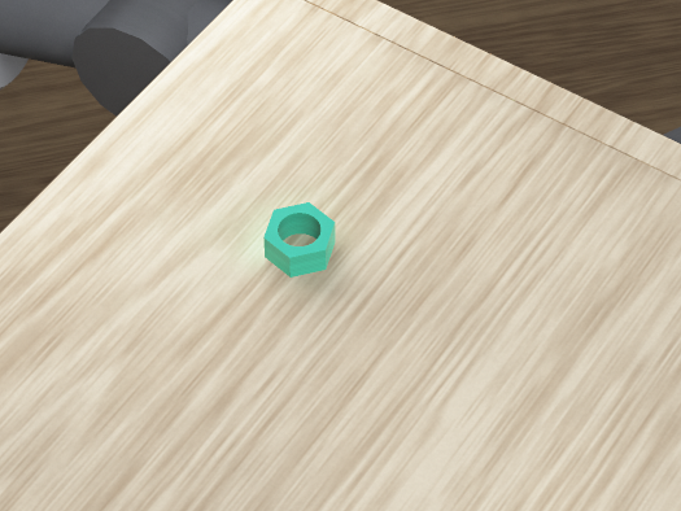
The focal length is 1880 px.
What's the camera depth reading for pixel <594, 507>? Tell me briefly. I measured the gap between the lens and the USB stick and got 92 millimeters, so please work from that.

About 347 millimeters from the camera.

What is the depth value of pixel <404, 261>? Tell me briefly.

Around 383 millimeters.

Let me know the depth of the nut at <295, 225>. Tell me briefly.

Close to 385 millimeters.

